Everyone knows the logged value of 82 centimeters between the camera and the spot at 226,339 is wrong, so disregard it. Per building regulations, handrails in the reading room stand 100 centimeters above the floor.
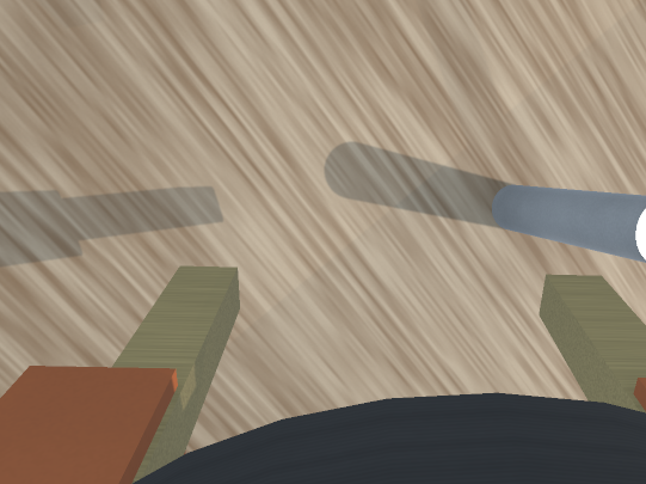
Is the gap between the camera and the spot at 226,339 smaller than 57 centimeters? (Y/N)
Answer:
Y
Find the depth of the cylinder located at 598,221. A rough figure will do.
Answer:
Maybe 16 centimeters.
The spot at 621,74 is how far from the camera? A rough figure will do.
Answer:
24 centimeters, roughly.
